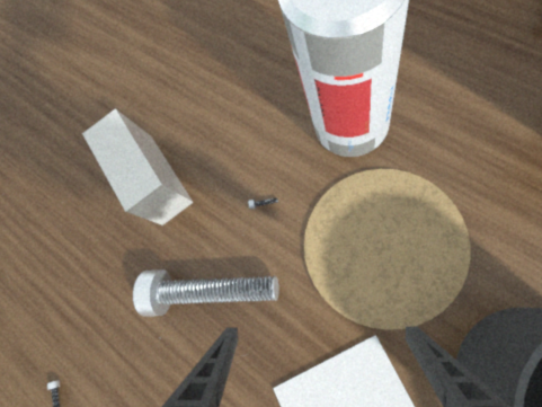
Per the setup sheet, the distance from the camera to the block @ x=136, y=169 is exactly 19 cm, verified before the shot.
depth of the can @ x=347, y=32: 10.6 cm
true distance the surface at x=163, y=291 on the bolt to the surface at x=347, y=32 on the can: 14.8 cm
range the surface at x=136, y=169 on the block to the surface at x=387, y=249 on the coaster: 13.3 cm
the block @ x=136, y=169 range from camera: 19 cm
